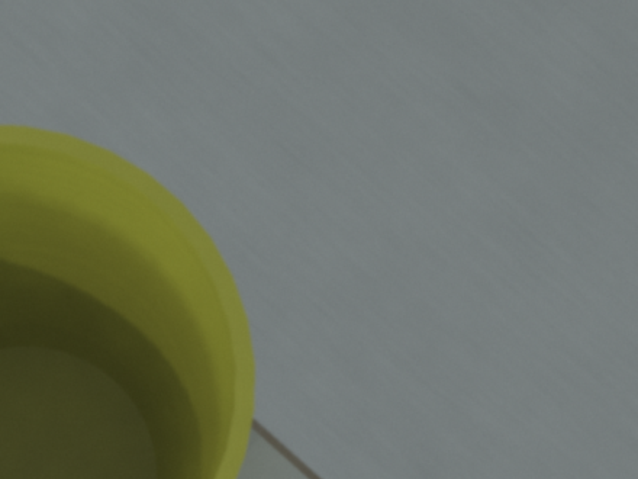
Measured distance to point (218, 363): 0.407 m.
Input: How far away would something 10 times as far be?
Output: 4.07 m
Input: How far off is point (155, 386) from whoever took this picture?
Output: 0.469 m
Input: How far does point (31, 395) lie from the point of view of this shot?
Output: 0.493 m
